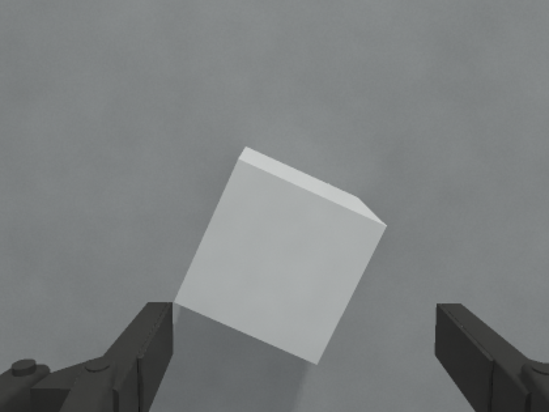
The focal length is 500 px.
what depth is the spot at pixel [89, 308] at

7.3 inches.

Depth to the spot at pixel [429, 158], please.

6.9 inches.

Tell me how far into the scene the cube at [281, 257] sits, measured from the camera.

5.4 inches.

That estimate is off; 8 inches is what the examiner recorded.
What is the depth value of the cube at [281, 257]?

8 inches.

